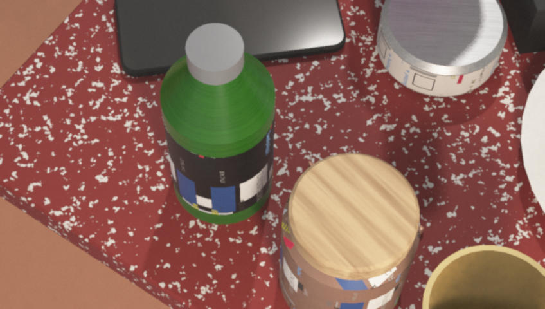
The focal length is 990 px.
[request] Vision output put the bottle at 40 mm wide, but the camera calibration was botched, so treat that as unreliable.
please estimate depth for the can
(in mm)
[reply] 650 mm.
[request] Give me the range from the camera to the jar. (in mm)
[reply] 512 mm.
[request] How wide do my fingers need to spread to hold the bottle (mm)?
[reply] 61 mm.
